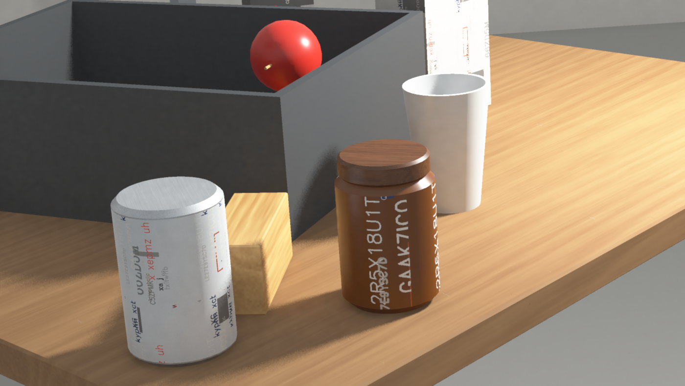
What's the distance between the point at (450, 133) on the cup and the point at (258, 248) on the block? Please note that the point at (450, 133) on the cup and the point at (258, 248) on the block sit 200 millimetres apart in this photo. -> 200 millimetres.
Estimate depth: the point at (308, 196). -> About 1030 millimetres.
